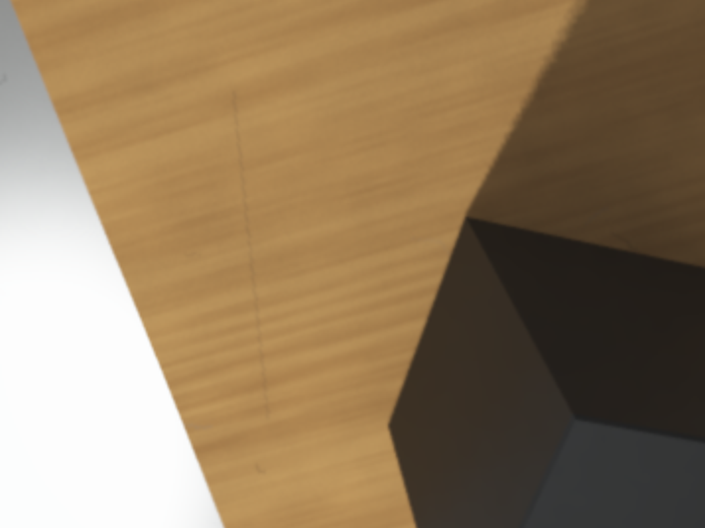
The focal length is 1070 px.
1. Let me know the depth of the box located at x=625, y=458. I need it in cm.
21.9 cm
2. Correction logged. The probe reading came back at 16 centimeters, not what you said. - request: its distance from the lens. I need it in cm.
16 cm
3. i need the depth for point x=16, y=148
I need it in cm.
19.9 cm
